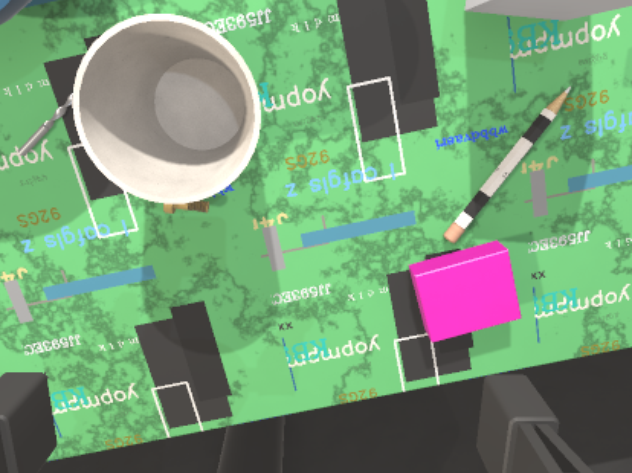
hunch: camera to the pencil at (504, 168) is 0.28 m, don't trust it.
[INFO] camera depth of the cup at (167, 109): 0.31 m
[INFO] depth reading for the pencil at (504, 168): 0.32 m
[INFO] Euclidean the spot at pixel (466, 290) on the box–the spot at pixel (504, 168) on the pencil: 0.08 m
